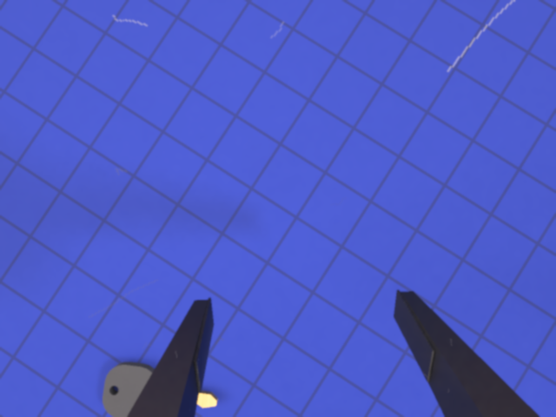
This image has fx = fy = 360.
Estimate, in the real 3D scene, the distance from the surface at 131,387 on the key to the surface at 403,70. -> 7.2in
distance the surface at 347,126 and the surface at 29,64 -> 5.8in
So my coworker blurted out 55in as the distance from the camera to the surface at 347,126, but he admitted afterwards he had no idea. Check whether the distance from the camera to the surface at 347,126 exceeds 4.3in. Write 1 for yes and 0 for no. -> 1
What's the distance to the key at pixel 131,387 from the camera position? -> 6in
